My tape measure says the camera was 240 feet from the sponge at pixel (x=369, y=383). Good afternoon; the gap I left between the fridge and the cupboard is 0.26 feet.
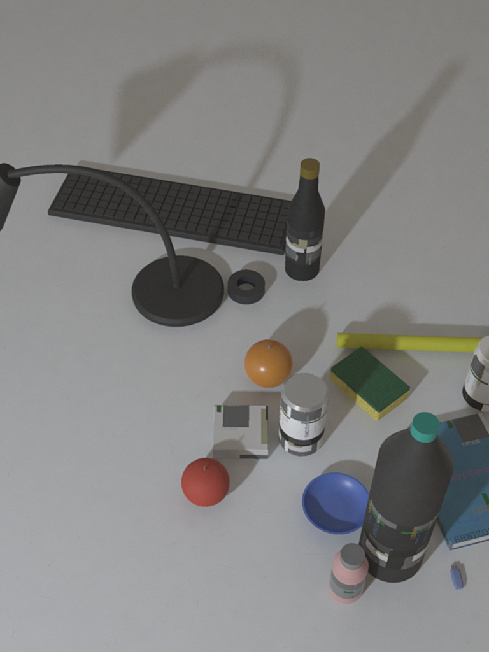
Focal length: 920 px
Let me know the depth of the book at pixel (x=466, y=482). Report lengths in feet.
4.3 feet

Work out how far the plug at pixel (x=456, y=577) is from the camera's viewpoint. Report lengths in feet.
4 feet

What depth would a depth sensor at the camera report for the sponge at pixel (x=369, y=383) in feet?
I think there's been a mix-up: it looks like 4.6 feet, not 240 feet.

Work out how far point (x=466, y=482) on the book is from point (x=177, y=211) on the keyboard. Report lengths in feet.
2.3 feet

